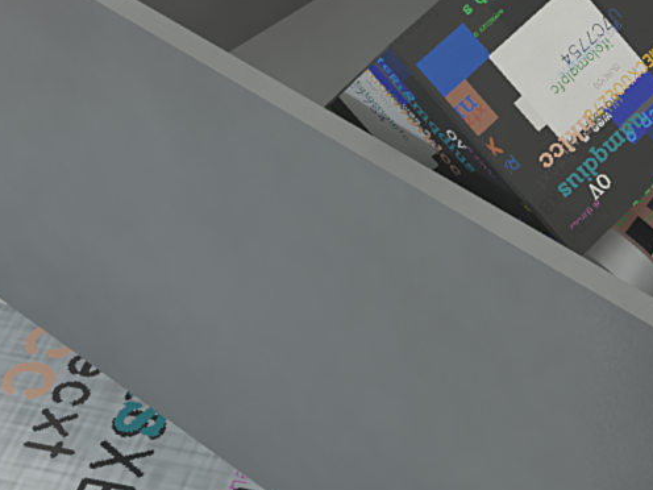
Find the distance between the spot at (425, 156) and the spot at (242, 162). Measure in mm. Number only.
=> 55
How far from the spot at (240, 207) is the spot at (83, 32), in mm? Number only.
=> 69
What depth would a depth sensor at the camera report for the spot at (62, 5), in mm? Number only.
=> 579
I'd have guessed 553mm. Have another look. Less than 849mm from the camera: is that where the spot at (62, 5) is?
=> yes
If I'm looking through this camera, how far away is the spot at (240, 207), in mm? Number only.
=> 565
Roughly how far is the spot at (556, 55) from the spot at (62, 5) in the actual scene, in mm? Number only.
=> 154
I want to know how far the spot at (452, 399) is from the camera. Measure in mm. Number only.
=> 536
